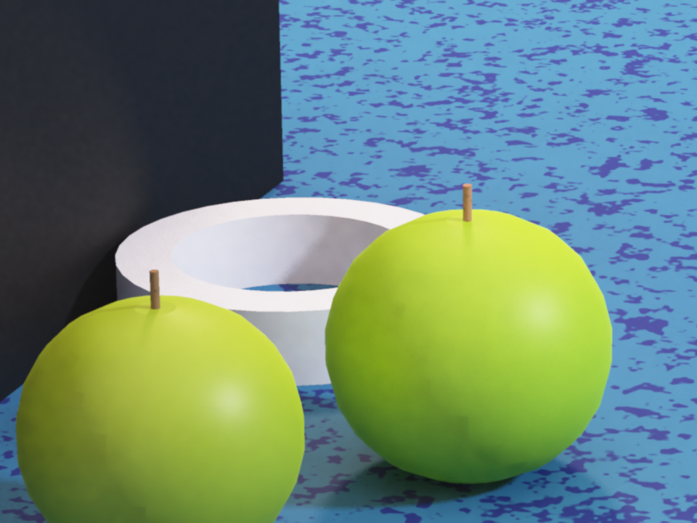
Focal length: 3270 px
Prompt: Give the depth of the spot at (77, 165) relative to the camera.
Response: 101.7 cm

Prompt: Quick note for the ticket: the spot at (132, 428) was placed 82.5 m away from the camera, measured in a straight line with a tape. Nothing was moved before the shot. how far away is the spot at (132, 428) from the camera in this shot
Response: 82.5 m can't be right. It looks like about 82.5 cm.

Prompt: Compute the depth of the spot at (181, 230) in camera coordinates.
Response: 105.7 cm

